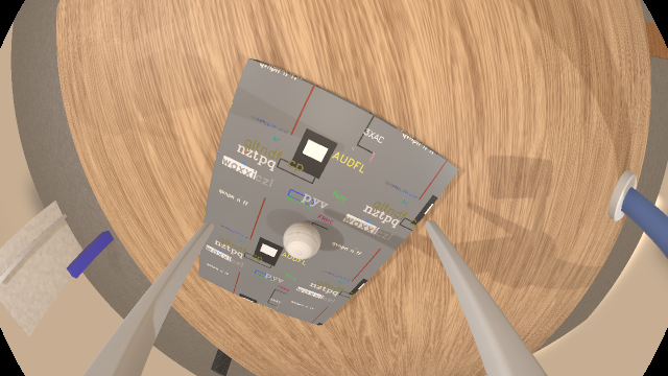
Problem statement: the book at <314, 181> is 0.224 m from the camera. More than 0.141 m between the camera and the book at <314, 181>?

yep

